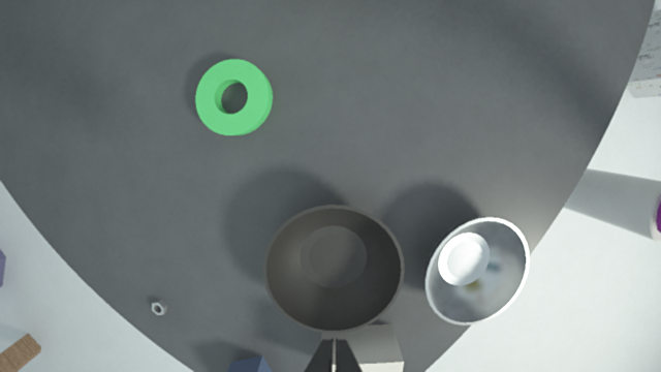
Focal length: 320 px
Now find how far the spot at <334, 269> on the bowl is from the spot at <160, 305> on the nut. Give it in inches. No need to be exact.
8 inches
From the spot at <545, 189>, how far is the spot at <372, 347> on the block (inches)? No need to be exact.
10 inches
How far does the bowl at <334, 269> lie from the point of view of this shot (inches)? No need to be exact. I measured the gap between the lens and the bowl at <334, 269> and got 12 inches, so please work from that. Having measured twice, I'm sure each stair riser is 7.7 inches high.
12 inches
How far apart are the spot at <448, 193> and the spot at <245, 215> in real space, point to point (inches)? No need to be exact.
8 inches
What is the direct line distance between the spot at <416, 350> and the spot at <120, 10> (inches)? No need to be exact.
20 inches
